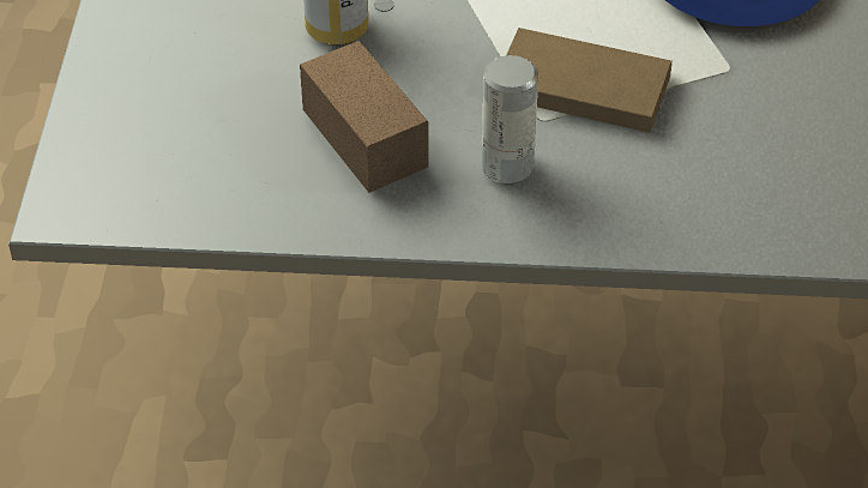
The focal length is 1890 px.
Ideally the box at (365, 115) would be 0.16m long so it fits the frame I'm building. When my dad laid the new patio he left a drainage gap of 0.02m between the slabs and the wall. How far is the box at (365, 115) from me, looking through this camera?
1.88m

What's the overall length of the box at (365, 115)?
0.15m

